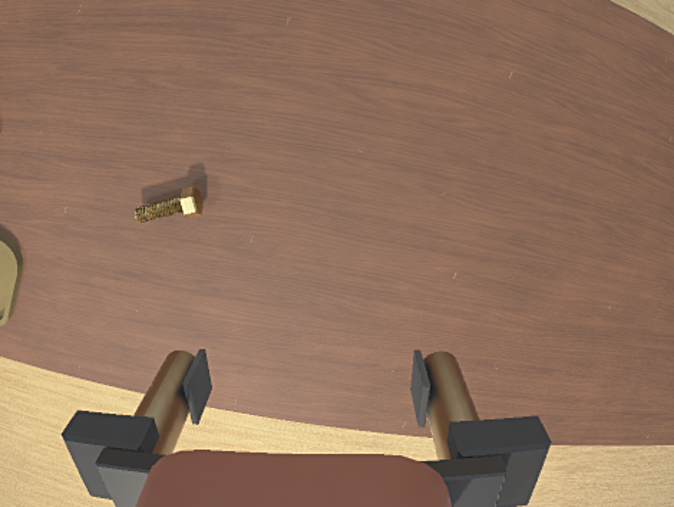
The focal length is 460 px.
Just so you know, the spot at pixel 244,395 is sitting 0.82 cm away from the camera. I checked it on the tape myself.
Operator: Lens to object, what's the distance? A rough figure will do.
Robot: Roughly 51 cm. The 0.82 cm figure must have the wrong number or unit.
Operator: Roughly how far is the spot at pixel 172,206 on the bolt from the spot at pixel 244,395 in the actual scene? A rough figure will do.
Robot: About 24 cm.
